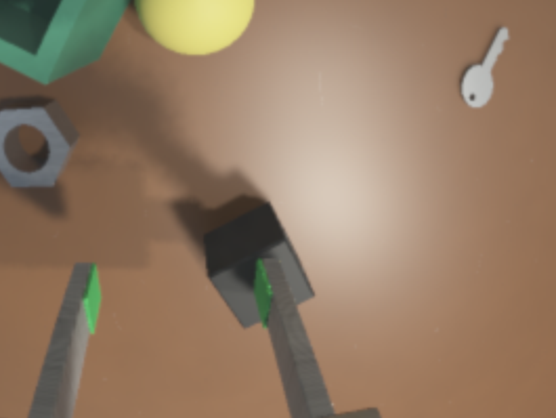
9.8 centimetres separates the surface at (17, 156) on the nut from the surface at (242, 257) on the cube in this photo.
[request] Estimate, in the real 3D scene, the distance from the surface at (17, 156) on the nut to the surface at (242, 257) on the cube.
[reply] 9.8 centimetres
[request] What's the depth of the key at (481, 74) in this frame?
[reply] About 16.7 centimetres
